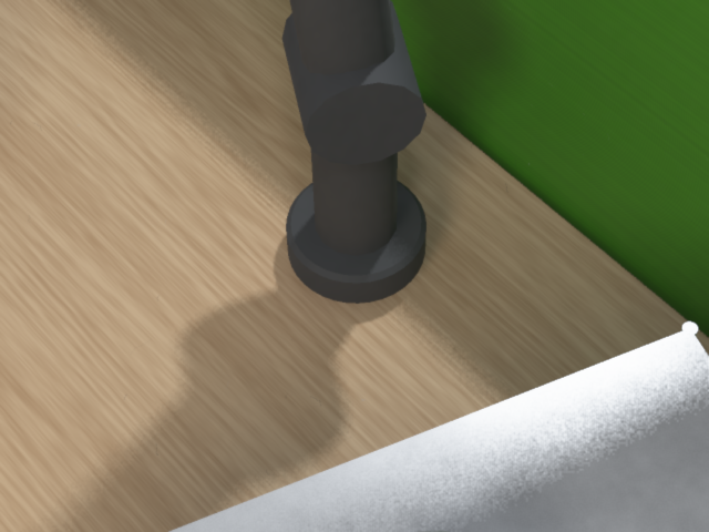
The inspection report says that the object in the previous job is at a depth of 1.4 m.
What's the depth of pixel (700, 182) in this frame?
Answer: 1.103 m
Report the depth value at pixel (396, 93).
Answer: 1.036 m
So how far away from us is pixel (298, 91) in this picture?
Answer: 1.063 m
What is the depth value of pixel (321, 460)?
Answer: 1.138 m
